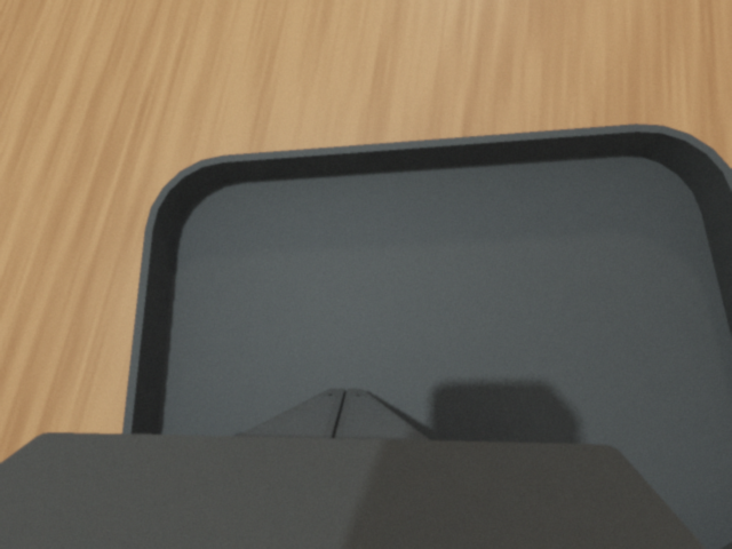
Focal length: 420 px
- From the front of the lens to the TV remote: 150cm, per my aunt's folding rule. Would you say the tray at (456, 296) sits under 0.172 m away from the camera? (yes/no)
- Yes.
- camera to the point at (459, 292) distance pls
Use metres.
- 0.139 m.
